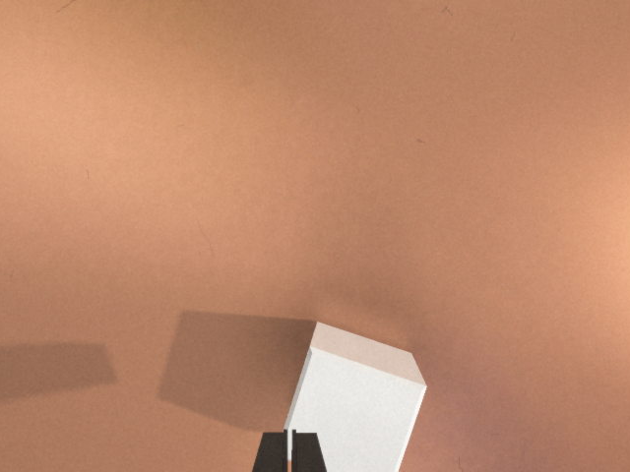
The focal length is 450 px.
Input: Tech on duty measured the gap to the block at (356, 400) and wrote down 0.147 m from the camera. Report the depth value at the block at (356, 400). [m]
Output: 0.147 m
